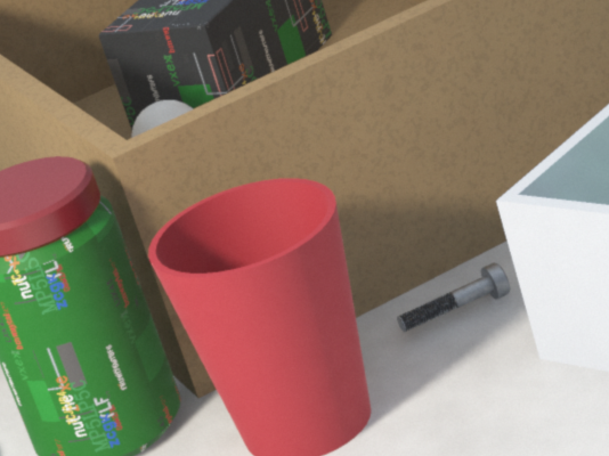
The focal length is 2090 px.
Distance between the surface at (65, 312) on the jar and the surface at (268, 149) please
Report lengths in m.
0.116 meters
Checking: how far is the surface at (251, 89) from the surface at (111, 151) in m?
0.066 meters
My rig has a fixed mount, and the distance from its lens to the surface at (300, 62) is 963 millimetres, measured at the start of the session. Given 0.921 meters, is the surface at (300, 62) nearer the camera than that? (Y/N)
N
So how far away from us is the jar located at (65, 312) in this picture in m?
0.908 meters
